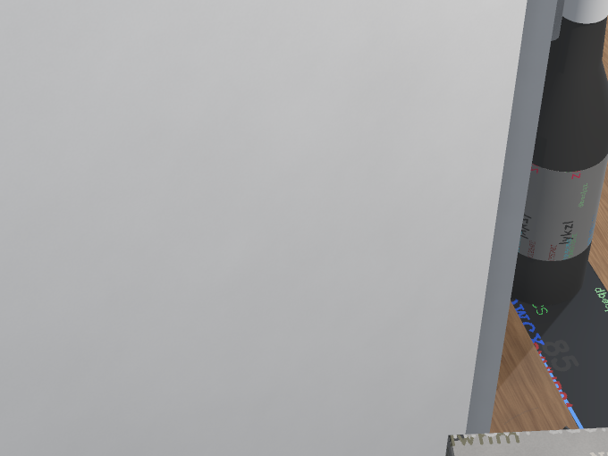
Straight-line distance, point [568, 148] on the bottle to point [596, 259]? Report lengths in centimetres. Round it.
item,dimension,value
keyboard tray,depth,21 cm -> 101
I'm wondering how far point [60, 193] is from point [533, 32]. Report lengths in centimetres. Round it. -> 20
